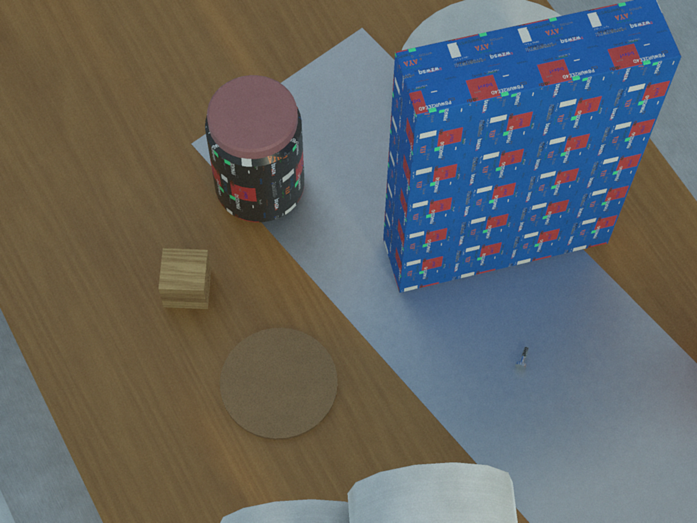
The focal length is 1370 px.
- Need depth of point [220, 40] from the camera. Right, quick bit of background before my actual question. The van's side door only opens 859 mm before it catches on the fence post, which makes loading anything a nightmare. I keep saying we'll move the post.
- 1322 mm
